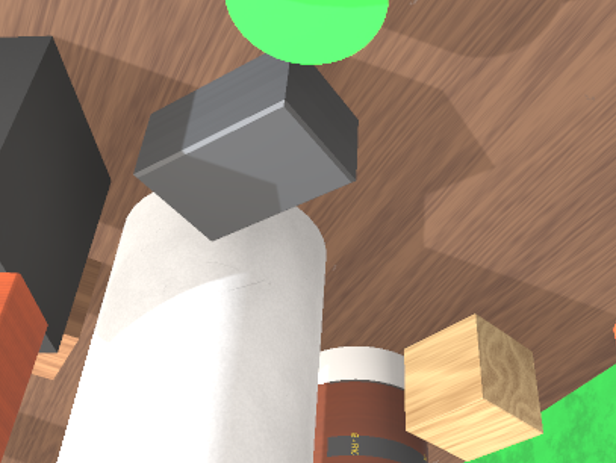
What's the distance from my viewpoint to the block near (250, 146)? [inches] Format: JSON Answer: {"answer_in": 7.8}
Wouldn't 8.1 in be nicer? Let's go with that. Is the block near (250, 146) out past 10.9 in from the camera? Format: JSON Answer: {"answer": false}
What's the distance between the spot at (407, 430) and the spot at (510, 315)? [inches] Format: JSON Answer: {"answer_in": 2.2}
